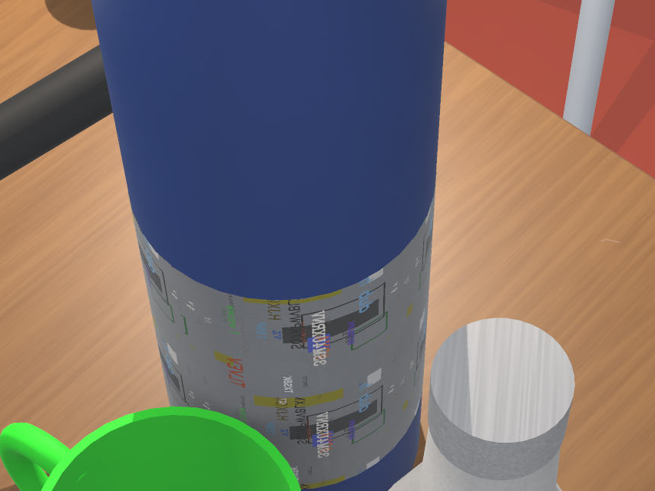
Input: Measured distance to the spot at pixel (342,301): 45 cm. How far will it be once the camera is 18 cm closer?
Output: 27 cm
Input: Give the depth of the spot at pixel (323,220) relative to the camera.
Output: 41.6 cm
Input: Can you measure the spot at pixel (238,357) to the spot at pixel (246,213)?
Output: 7.3 cm
